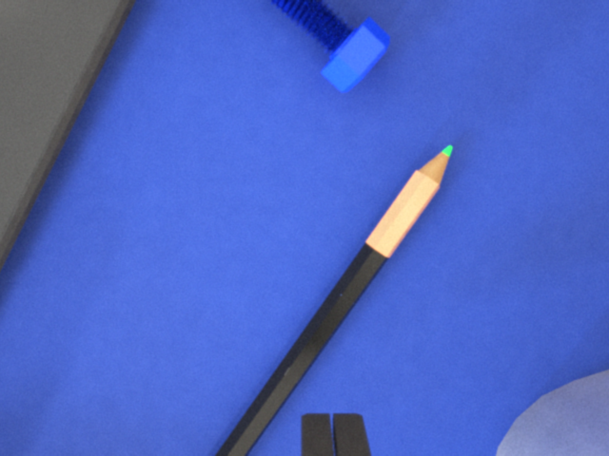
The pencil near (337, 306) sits 15.2 cm from the camera.
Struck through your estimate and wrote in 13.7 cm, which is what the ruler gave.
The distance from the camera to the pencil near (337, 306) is 13.7 cm.
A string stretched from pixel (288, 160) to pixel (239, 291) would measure 3.6 cm.
